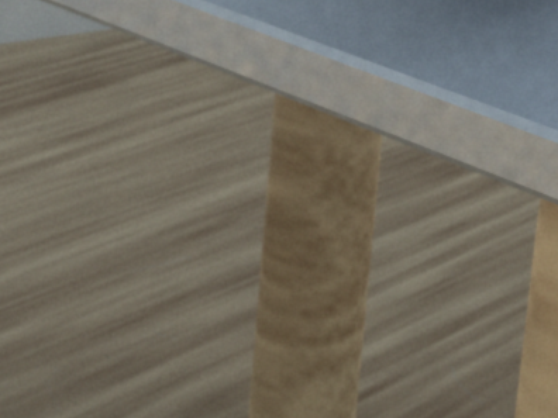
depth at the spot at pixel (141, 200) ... 63.7 centimetres
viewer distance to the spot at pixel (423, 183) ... 67.1 centimetres
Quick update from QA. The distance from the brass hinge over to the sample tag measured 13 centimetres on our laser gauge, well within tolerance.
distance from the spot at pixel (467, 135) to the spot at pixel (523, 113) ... 0.8 centimetres
